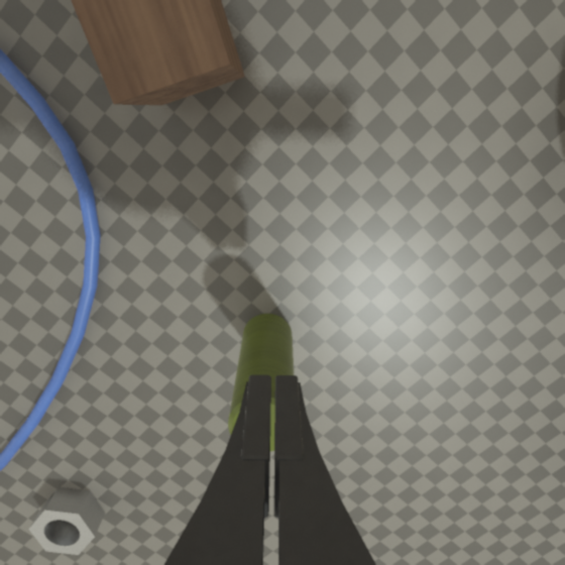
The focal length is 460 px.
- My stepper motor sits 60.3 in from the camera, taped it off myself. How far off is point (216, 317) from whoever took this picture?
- 7.3 in
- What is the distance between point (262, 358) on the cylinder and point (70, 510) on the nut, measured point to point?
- 5.1 in
